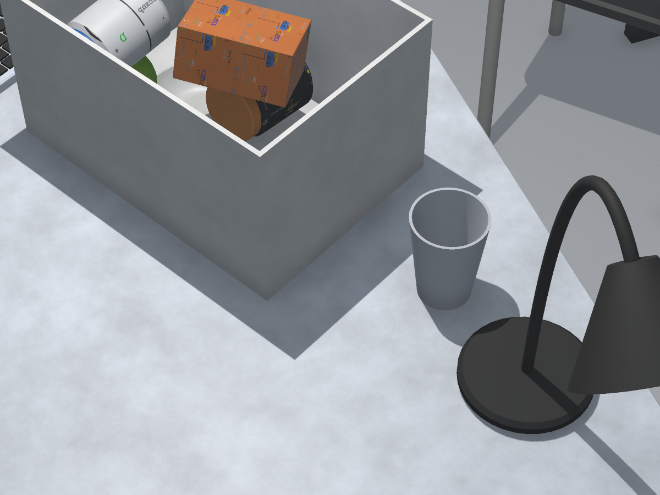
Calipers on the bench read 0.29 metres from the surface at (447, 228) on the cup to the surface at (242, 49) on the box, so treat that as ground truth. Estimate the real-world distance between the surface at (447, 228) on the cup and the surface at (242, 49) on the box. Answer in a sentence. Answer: I get 0.29 metres.
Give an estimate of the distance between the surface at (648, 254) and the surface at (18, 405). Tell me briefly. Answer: 1.62 metres
